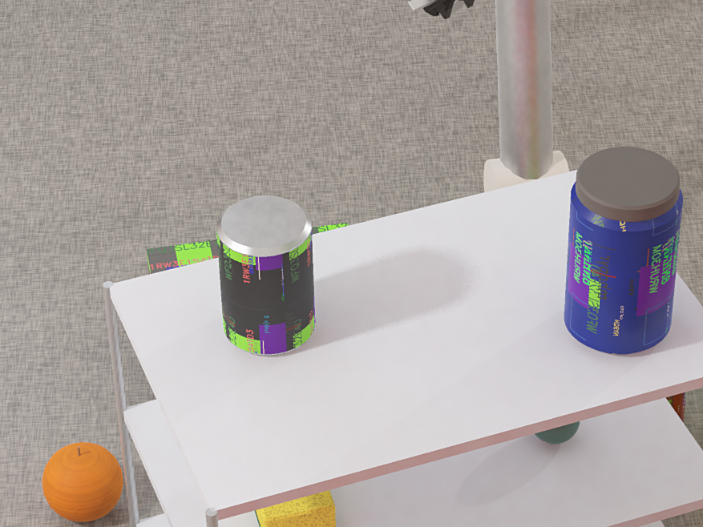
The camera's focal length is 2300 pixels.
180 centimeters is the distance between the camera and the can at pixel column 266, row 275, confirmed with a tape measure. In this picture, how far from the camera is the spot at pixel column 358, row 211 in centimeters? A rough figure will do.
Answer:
248
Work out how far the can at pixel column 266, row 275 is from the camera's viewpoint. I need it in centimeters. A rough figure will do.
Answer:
180
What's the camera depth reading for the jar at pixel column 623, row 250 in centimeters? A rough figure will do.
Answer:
178
